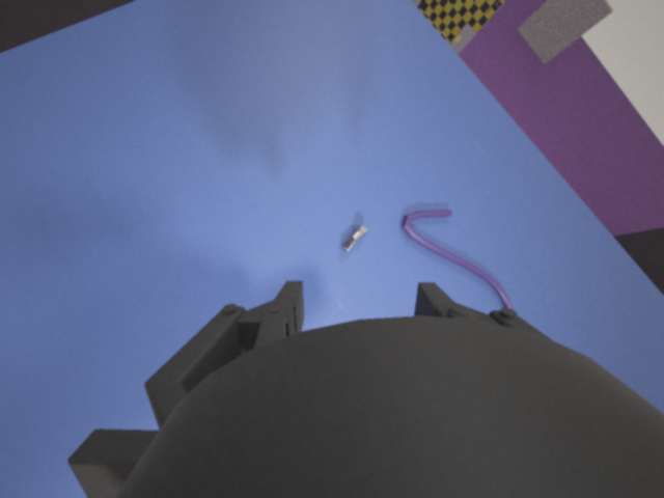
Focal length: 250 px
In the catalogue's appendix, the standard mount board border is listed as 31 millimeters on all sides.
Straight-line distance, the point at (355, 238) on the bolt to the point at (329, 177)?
55 millimeters.
